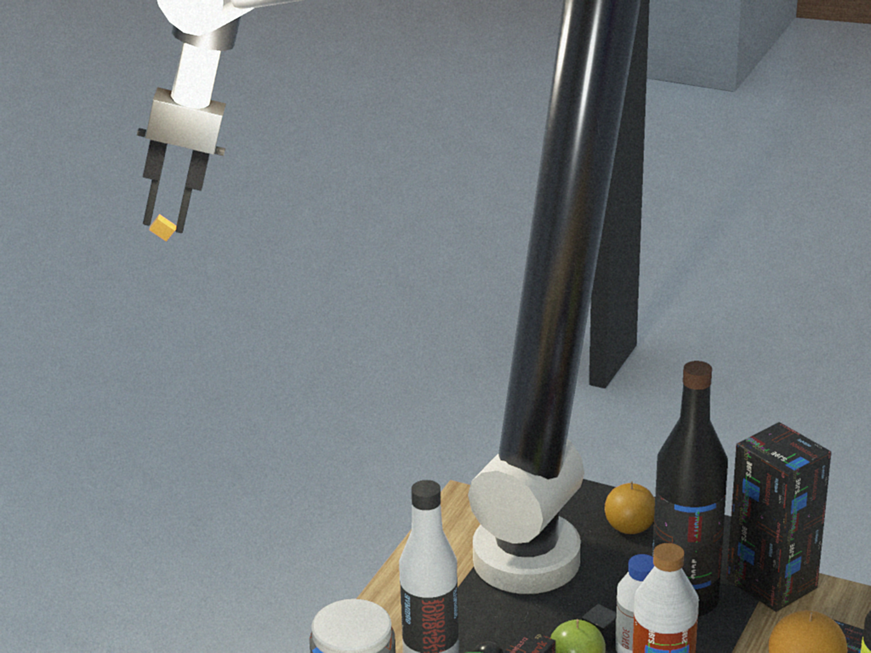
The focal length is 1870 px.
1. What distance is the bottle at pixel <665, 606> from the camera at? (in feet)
6 feet.
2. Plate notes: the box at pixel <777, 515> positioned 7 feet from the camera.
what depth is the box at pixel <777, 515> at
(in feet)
7 feet.
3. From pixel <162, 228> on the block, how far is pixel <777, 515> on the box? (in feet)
3 feet.
